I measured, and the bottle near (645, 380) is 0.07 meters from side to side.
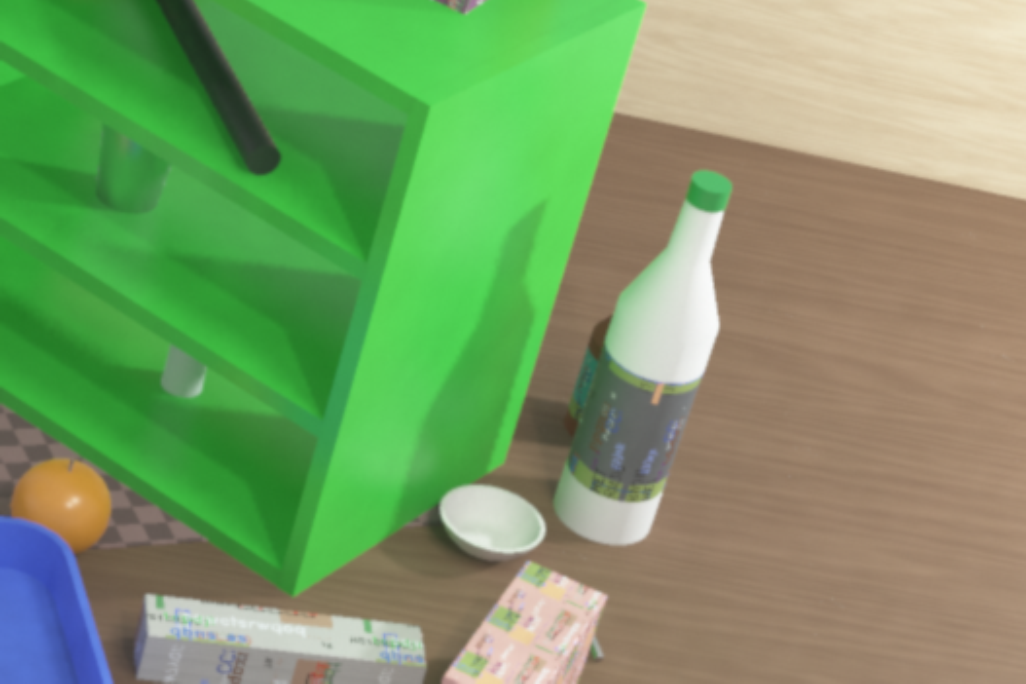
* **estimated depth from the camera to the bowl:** 2.5 meters
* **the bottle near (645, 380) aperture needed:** 0.07 meters
